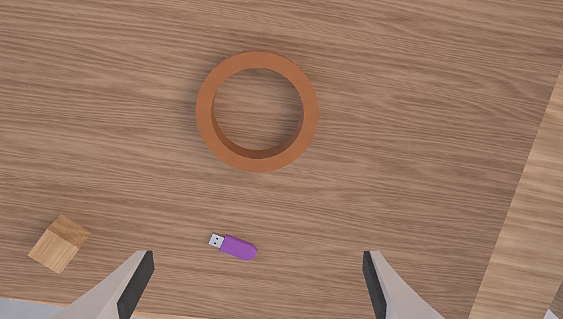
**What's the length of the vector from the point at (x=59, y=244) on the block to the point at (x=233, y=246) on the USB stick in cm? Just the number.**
15.2

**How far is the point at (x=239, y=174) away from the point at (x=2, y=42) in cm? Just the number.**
22

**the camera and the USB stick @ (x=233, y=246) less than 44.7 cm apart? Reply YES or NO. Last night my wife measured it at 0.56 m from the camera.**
NO

